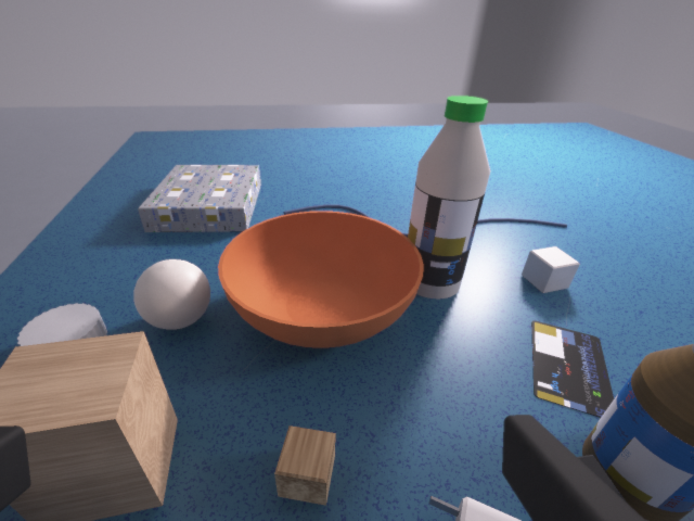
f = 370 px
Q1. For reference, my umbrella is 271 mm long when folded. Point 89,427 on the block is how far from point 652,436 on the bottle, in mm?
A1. 259 mm

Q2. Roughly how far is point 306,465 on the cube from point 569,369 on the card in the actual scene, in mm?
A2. 216 mm

